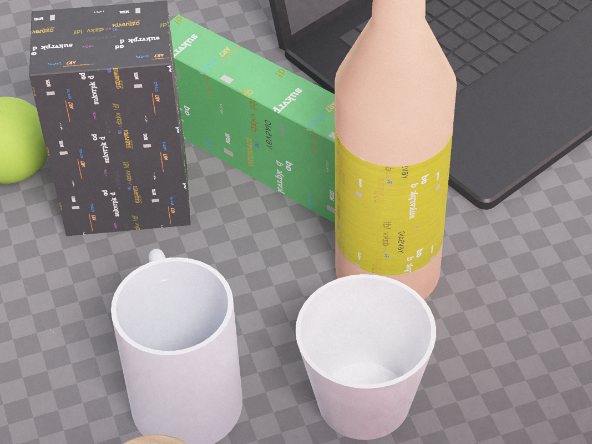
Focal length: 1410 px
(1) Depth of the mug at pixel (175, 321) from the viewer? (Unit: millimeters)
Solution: 934
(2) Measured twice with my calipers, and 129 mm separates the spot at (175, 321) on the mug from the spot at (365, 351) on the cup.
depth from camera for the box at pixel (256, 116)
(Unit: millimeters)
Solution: 1008
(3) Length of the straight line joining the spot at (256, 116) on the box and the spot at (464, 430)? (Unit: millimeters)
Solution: 269
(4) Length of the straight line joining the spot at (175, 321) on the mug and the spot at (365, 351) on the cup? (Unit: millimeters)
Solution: 129
